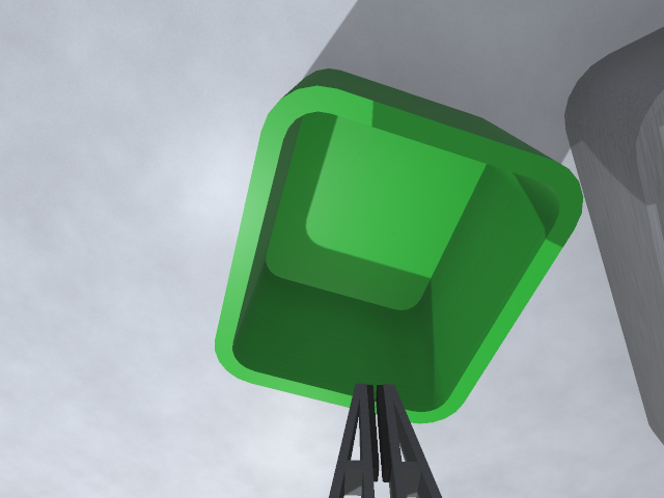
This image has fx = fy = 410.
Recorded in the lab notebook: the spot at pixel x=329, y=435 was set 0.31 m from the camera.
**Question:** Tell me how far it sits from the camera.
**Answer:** 0.31 m

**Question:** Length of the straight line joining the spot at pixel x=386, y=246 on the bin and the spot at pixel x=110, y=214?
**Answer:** approximately 0.157 m

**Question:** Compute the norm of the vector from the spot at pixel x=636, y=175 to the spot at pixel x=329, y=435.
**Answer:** approximately 0.256 m

